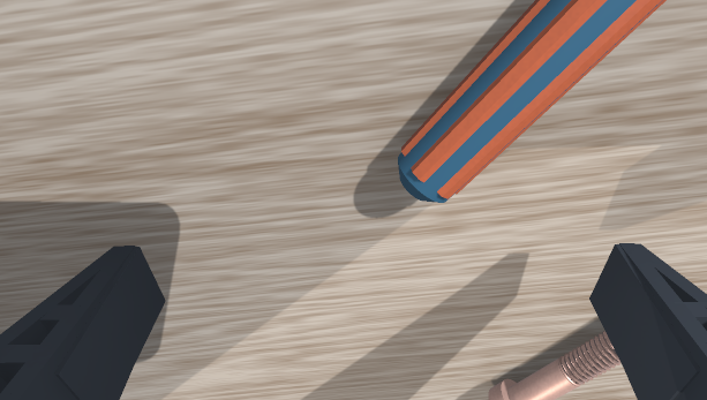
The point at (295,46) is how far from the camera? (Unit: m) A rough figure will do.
I'd say 0.08 meters.
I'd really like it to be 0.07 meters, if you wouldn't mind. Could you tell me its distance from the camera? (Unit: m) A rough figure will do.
I'd estimate 0.08 meters.
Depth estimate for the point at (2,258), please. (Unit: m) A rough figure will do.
Estimated at 0.11 meters.
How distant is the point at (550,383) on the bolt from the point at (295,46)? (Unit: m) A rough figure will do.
My estimate is 0.12 meters.
